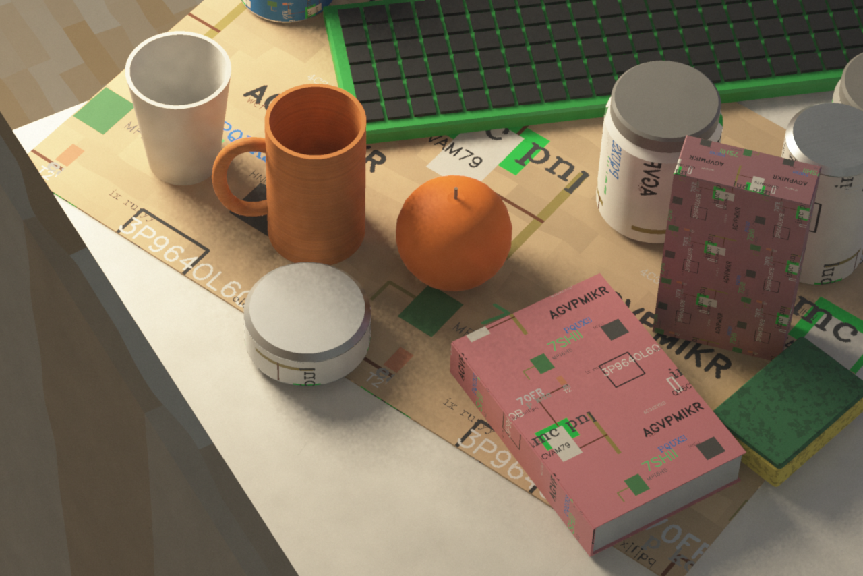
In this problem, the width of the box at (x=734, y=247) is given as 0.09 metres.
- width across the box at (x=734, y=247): 0.09 metres
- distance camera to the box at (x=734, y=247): 1.86 metres
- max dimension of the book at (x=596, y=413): 0.17 metres
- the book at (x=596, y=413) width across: 0.12 metres
